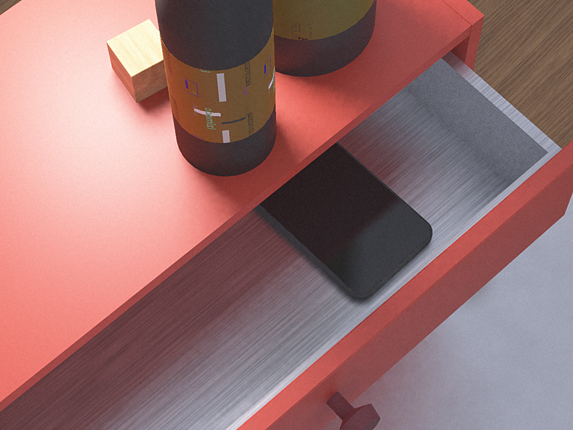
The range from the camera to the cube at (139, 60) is 827 mm.
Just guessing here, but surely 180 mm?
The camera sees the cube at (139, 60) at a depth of 827 mm.
